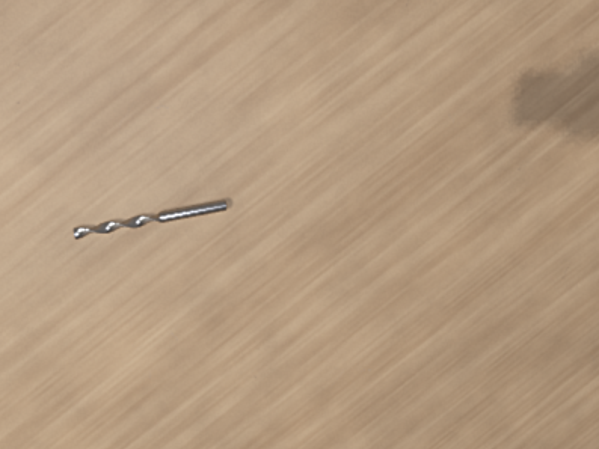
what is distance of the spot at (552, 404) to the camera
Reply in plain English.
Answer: 0.458 m from the camera.
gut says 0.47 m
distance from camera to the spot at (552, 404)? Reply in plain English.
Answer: Estimated at 0.458 m.
